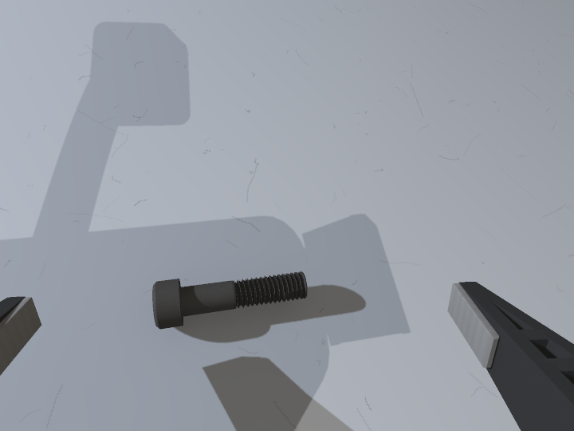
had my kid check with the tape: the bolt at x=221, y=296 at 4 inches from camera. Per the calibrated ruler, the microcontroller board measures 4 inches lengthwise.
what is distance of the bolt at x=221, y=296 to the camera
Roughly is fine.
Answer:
The stated value is 4 inches.
